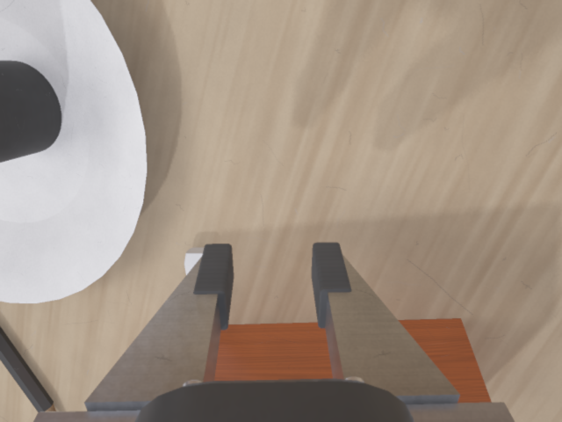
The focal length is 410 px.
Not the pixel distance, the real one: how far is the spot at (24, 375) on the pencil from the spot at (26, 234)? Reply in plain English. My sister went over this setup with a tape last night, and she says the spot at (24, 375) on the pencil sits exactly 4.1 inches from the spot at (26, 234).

Between the spot at (24, 375) on the pencil and the spot at (26, 234), the distance is 4.1 inches.

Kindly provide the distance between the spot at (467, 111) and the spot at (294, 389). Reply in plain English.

A straight line from the spot at (467, 111) to the spot at (294, 389) would be 5.5 inches long.

